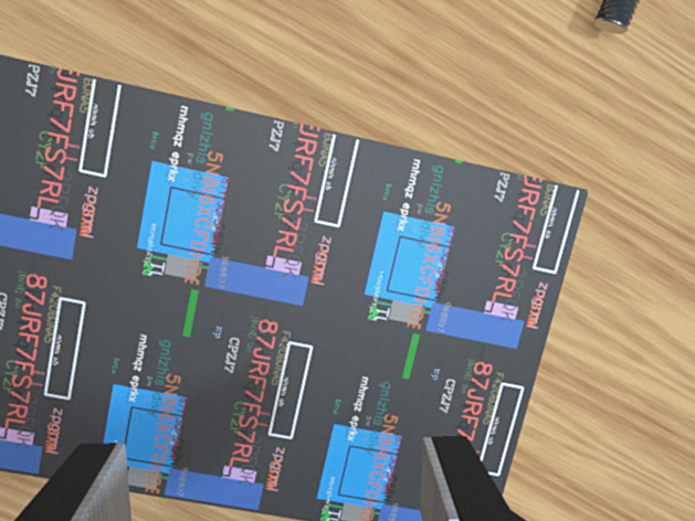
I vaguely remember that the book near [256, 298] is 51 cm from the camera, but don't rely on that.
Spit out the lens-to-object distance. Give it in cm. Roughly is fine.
approximately 20 cm
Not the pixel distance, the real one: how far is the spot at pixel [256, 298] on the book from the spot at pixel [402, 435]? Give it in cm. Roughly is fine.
approximately 7 cm
